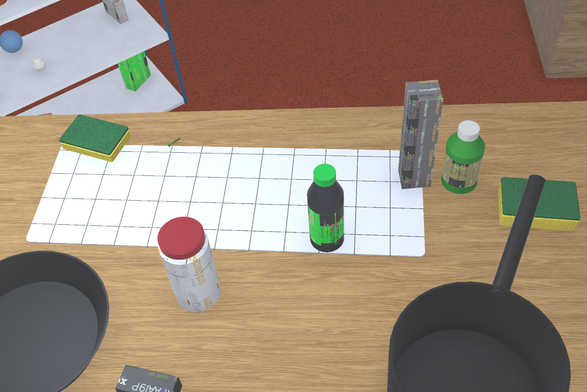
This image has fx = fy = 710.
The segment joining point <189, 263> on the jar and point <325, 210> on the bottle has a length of 20.1 centimetres.
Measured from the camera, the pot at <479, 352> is 93.5 centimetres away.
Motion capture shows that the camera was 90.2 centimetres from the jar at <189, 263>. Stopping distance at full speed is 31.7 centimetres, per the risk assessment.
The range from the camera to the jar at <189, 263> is 90.2 centimetres.
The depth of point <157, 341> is 97.6 centimetres.
